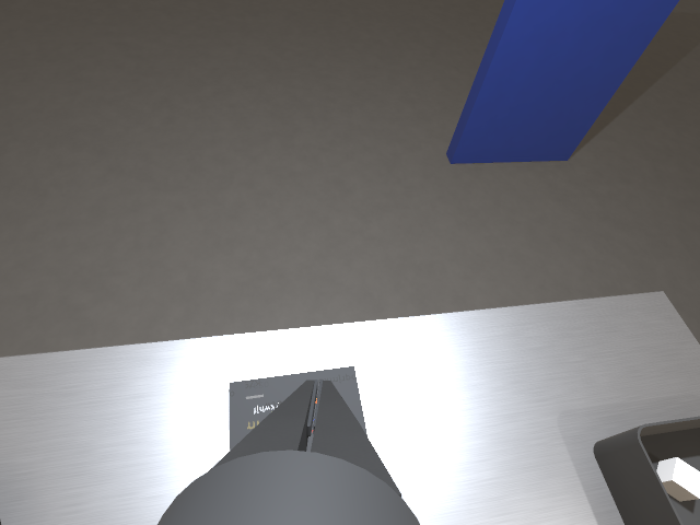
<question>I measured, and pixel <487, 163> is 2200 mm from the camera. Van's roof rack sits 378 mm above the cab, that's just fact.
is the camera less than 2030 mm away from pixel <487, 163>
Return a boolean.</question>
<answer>false</answer>
